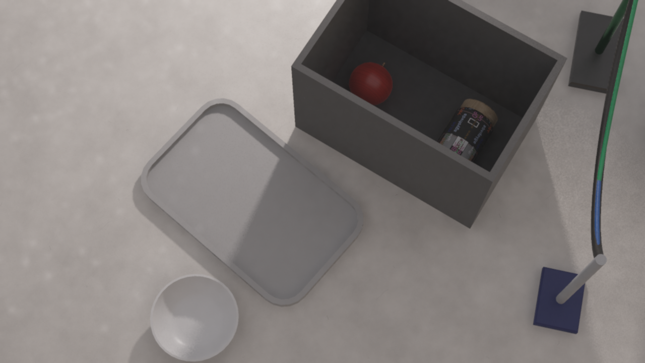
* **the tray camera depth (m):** 1.57
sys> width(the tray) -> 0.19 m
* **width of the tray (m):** 0.19
